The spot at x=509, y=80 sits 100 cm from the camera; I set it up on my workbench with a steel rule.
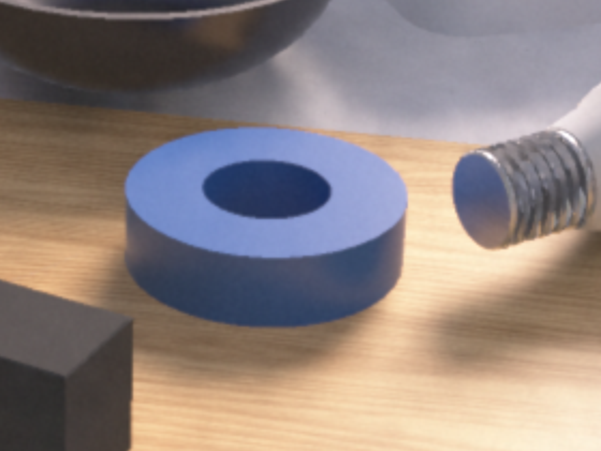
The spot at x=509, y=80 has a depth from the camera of 100 cm.
